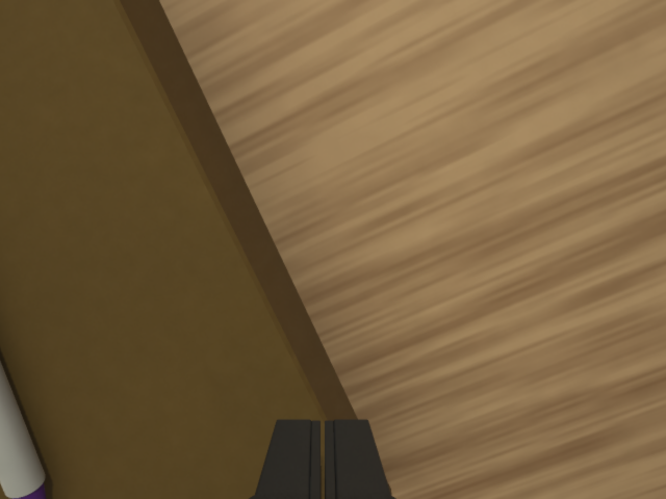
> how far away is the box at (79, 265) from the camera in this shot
0.121m.
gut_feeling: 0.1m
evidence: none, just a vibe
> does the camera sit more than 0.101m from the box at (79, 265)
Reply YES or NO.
YES.
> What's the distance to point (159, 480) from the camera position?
0.141m.
